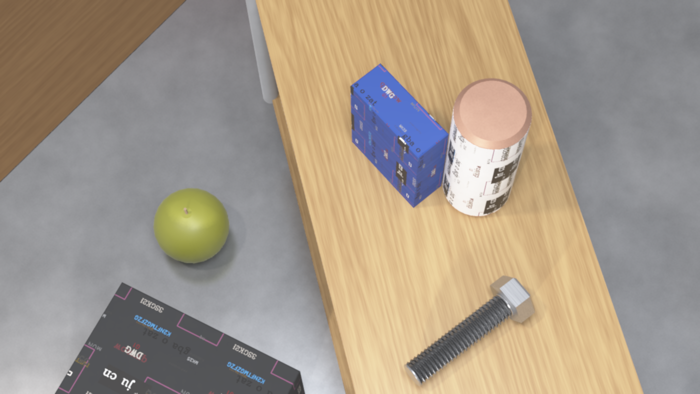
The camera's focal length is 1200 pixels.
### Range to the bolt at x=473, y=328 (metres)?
The camera is 0.86 meters from the bolt at x=473, y=328.

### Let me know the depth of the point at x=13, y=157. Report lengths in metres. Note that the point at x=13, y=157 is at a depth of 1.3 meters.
According to the information above, 1.3 meters.

